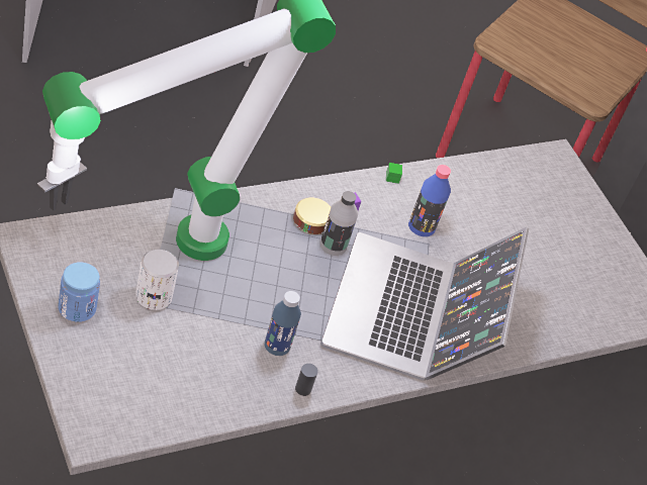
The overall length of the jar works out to 0.12 metres.
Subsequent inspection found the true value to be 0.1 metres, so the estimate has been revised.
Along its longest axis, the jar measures 0.1 metres.
